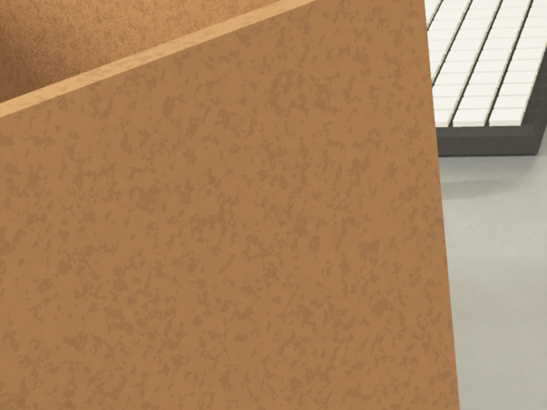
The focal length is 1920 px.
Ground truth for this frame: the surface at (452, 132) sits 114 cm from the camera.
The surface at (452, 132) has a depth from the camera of 114 cm.
